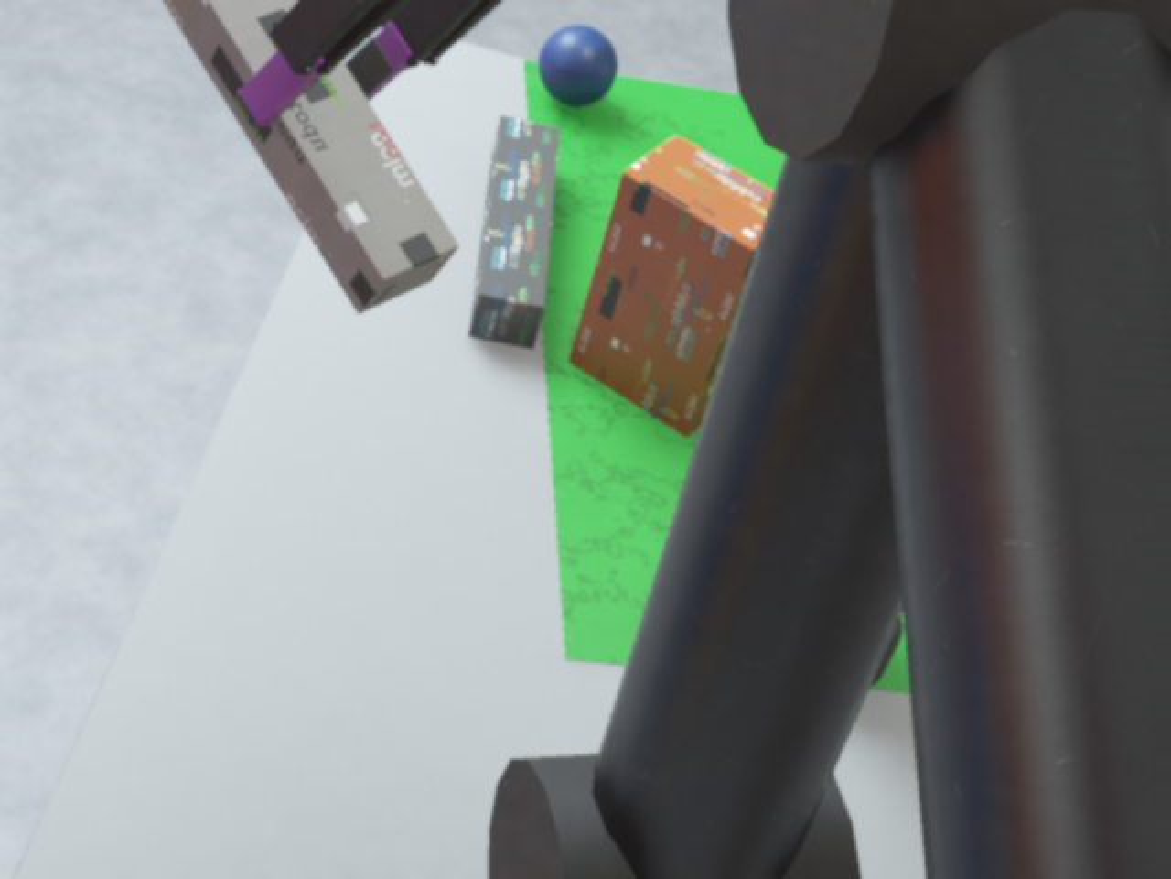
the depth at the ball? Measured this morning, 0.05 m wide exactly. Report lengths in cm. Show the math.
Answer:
Physical span = 5.0 cm (from the question)
Edges: (538, 65), (617, 65)
Span in pixels = 617 - 538 = 79 px
Focal length ≈ 1960 px
Distance = focal length * physical span / span in pixels = 1960 * 5.0 / 79 = 124.1 cm
